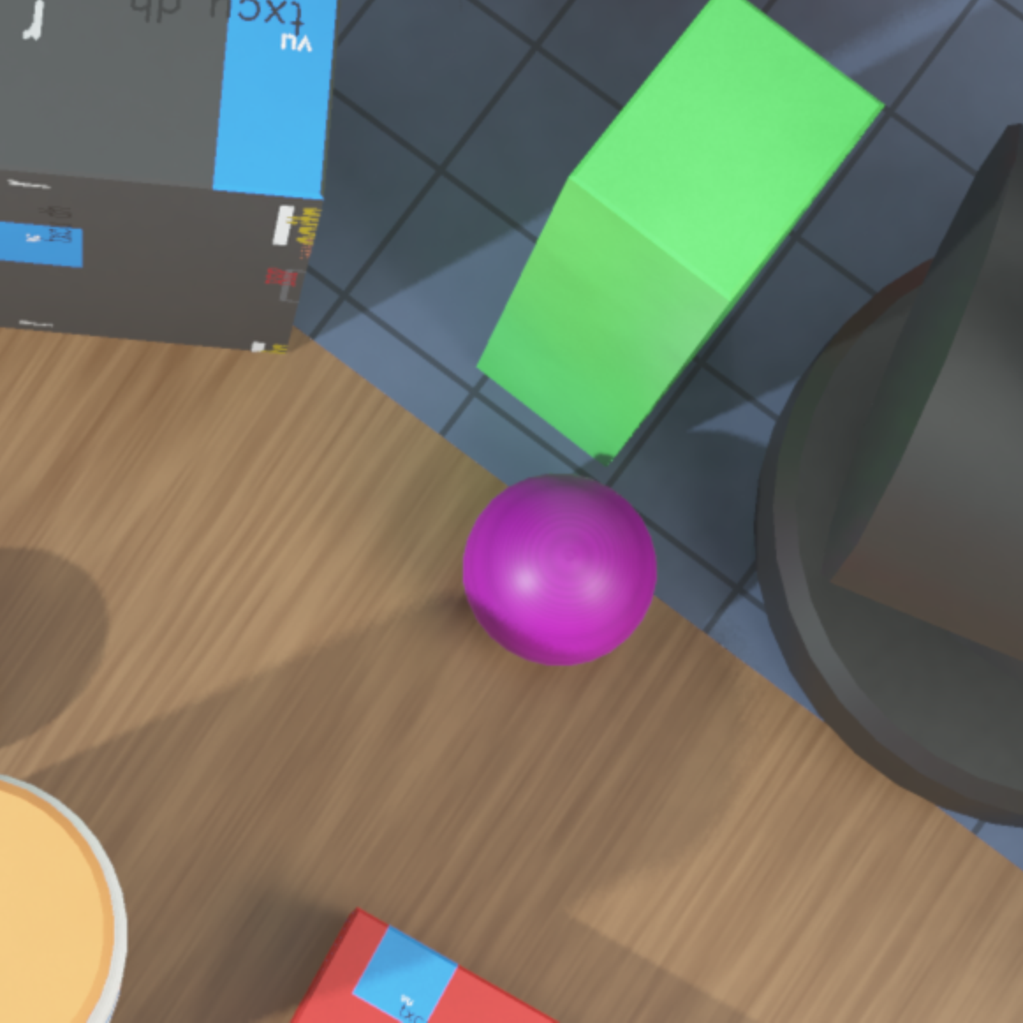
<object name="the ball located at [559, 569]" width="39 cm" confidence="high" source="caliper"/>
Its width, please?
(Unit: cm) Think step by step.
39 cm can't be right, so I'll go by the picture.
Distance from the camera ≈ 89.6 cm
Edges: (463, 569), (655, 569)
Size in the image = 655 − 463 = 192 px
Focal length ≈ 4380 px
Actual size = distance from the camera × size in the image / focal length = 89.6 × 192 / 4380 = 3.9 cm
